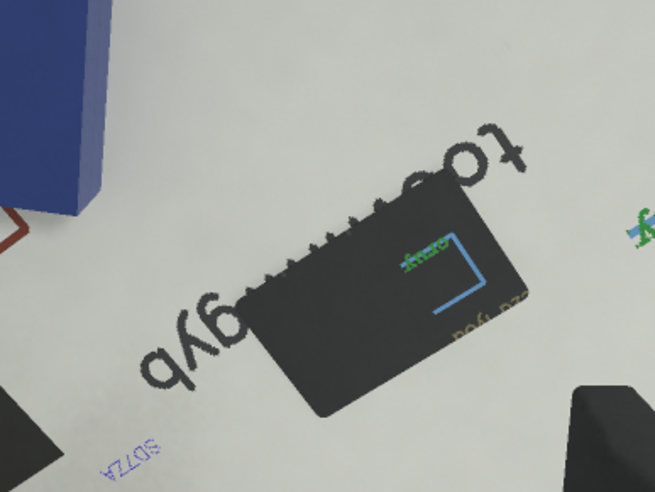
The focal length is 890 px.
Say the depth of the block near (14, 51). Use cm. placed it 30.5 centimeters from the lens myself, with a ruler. 30.5
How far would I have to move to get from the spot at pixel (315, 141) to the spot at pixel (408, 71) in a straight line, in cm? 4.5
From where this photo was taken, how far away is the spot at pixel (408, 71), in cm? 34.2
